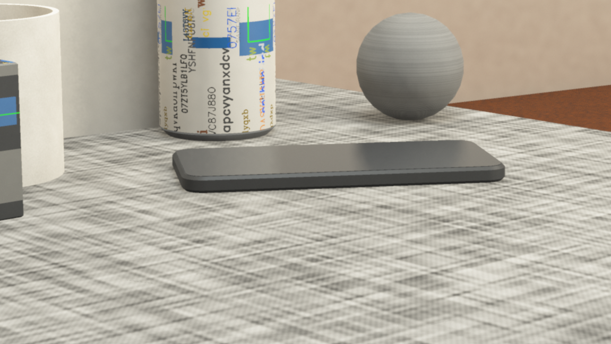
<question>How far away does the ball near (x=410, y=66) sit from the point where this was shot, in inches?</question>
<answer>39.7</answer>
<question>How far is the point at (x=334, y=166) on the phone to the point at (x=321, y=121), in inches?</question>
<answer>7.1</answer>
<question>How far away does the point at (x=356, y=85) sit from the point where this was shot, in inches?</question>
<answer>195.3</answer>
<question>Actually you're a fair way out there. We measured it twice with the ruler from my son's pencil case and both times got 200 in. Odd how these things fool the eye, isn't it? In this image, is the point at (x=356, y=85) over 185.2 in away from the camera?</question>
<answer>Yes.</answer>
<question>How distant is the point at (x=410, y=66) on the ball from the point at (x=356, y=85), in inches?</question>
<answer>159.6</answer>
